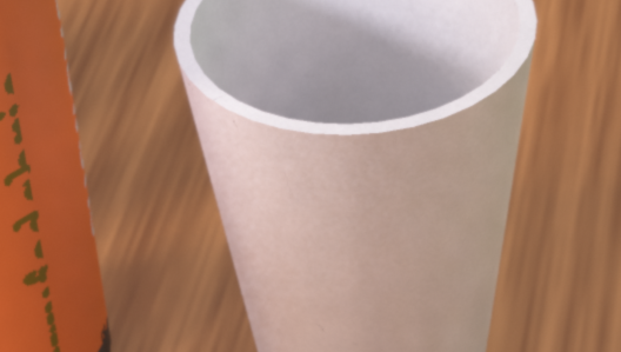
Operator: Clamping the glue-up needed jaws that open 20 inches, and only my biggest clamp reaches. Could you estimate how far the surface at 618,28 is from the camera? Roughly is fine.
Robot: roughly 21 inches
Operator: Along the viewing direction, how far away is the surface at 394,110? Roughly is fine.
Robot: roughly 18 inches
